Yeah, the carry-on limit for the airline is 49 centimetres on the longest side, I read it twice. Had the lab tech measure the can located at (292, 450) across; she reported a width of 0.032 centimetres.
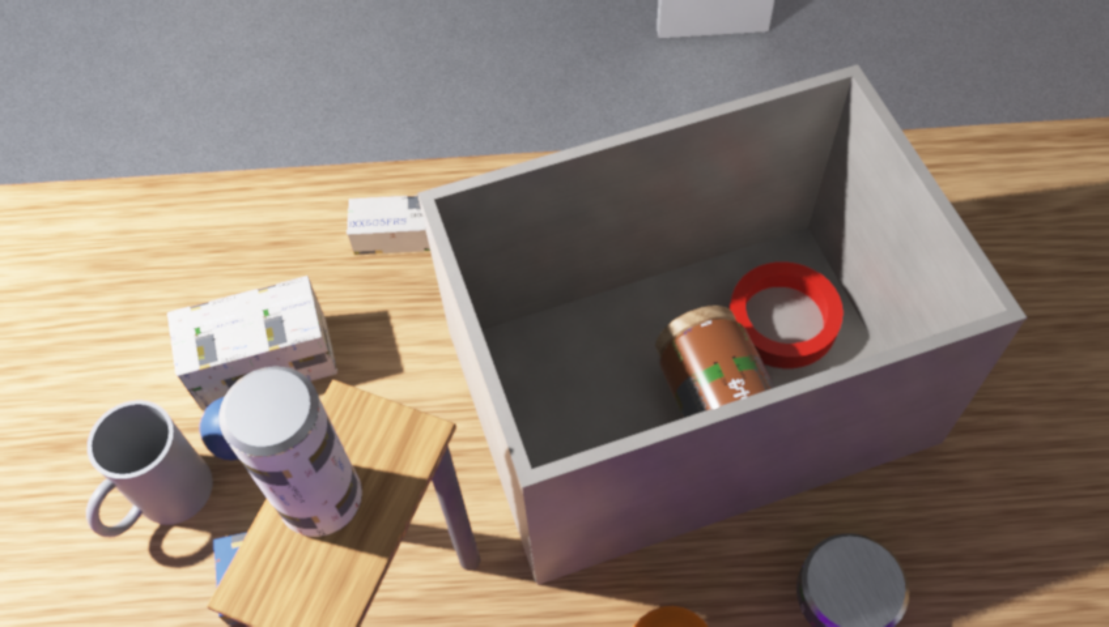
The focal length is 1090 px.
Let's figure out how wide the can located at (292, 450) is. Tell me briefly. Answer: I think there's been a mix-up: it looks like 5.1 centimetres, not 0.032 centimetres.
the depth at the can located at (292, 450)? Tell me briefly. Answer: The camera is 57.4 centimetres from the can located at (292, 450).
